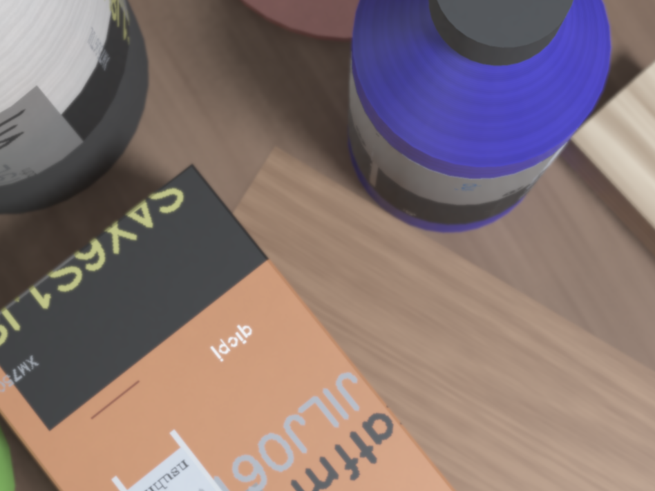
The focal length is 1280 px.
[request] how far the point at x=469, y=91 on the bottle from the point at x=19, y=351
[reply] 5.2 inches
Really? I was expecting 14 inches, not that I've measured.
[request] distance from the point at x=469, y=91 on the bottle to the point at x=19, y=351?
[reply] 5.2 inches
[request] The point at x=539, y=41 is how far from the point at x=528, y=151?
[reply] 1.6 inches
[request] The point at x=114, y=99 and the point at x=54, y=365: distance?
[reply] 3.2 inches
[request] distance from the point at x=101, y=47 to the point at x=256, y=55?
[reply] 3.2 inches
